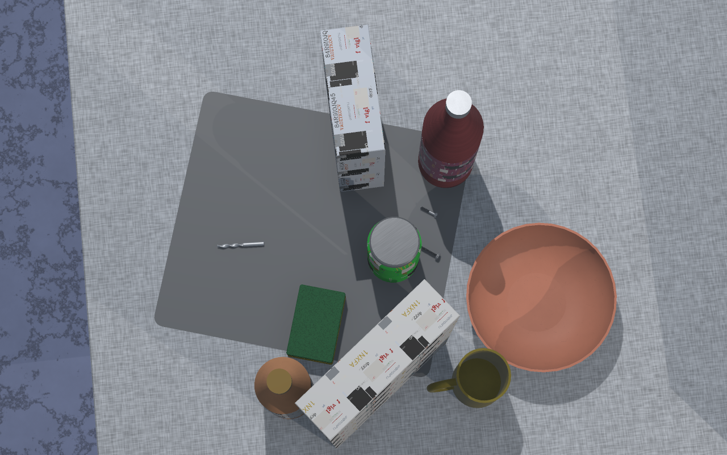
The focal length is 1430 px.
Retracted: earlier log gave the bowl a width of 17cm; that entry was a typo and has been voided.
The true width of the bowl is 20cm.
